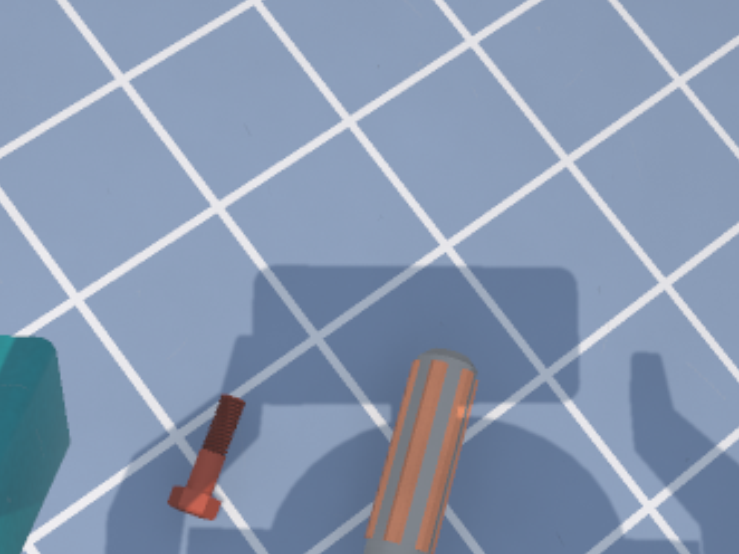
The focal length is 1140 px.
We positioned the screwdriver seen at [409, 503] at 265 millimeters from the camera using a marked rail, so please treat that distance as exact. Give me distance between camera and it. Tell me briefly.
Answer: Depth: 265 millimeters.
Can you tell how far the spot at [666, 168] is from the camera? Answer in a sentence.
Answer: It's 317 millimeters away.
